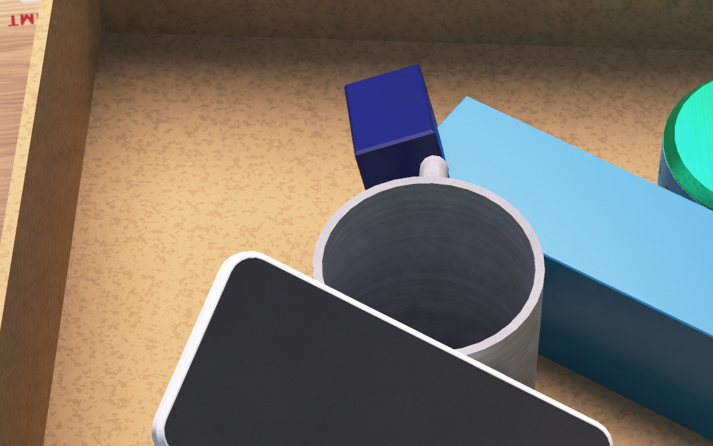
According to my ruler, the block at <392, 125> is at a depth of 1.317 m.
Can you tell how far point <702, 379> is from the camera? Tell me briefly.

Depth: 1.307 m.

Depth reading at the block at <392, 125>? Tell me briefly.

1.317 m from the camera.

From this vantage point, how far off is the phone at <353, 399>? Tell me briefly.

1.134 m from the camera.

